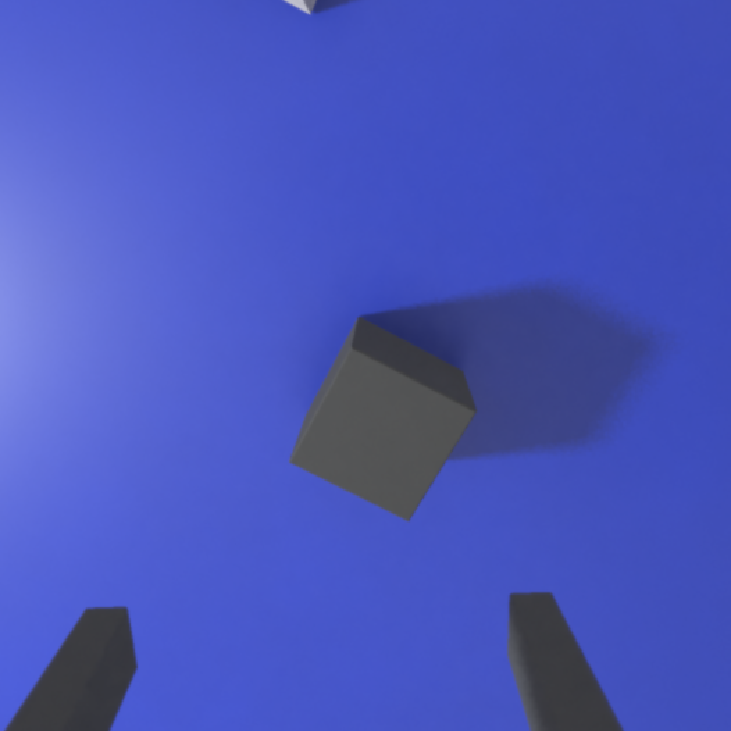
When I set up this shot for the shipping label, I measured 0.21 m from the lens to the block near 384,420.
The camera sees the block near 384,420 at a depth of 0.21 m.
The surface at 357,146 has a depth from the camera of 0.23 m.
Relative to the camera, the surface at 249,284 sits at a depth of 0.25 m.
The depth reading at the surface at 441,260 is 0.24 m.
